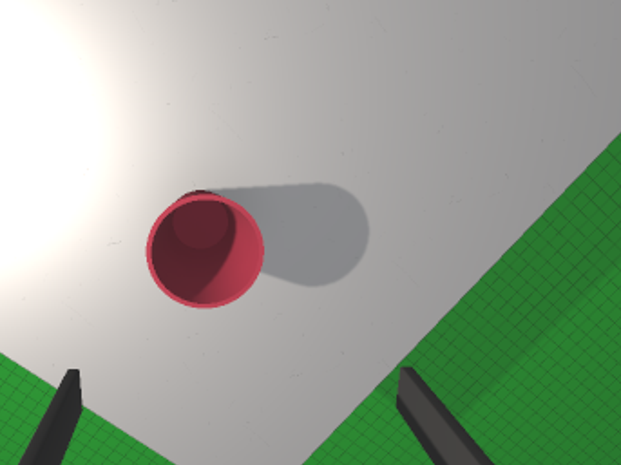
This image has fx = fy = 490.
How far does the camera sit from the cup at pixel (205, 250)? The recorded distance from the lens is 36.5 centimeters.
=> 36.5 centimeters
